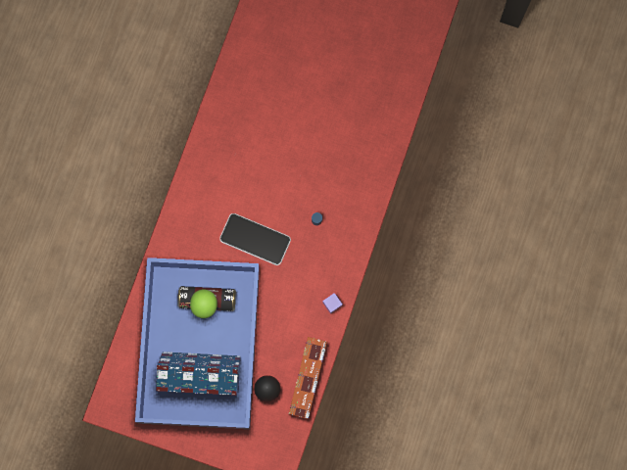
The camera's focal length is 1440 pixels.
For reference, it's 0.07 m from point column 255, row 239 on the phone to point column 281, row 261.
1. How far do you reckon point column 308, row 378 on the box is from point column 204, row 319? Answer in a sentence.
I get 0.24 m.
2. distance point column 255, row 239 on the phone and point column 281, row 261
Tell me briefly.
0.07 m
